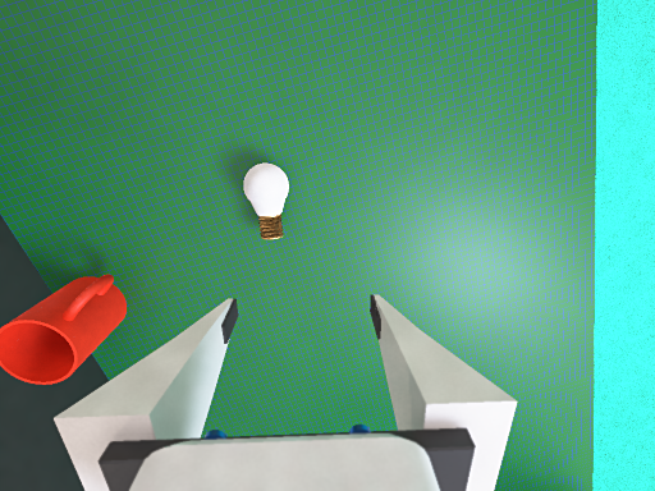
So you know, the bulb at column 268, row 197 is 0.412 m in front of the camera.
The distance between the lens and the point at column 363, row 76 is 0.428 m.
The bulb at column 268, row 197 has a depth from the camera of 0.412 m.
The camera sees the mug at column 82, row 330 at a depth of 0.407 m.
